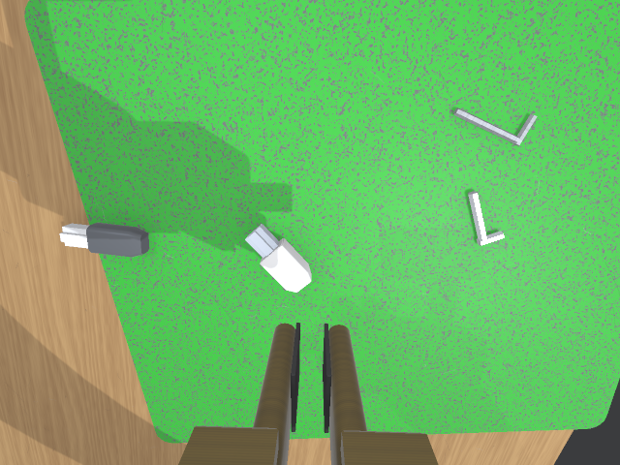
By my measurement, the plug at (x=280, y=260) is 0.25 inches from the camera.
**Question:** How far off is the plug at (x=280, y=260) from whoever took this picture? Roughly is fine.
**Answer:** I think there's been a mix-up: it looks like 6 inches, not 0.25 inches.

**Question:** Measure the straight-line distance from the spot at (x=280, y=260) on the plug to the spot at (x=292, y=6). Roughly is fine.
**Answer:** 5 inches.

